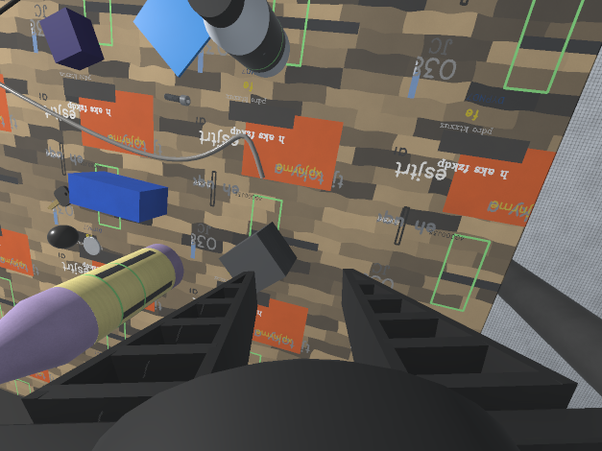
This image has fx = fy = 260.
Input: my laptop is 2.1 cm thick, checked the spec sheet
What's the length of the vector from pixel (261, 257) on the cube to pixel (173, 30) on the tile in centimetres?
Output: 22.3 cm.
